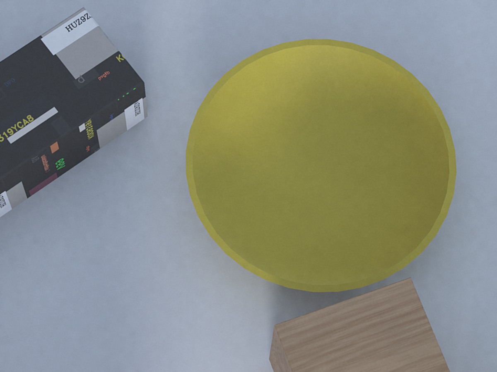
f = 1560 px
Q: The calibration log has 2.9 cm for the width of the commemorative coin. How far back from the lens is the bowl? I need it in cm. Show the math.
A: Actual size ≈ 11.4 cm
Opposite edges: (185, 165), (455, 165)
Apparent size = 455 - 185 = 270 px
Depth = focal length × actual size / apparent size = 1560 × 11.4 / 270 = 65.9 cm
